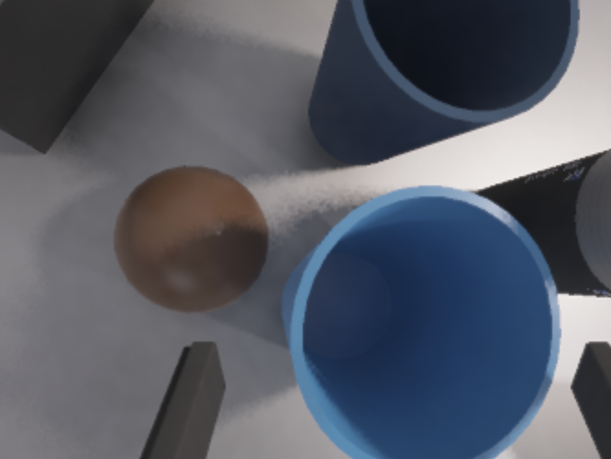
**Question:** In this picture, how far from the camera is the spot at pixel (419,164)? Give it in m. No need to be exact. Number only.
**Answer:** 0.25

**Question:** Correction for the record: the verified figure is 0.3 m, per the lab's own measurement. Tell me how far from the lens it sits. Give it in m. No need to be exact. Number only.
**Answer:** 0.3

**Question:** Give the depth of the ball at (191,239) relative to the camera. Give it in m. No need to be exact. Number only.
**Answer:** 0.21

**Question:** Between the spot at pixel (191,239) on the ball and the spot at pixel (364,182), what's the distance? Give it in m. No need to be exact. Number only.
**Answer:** 0.12

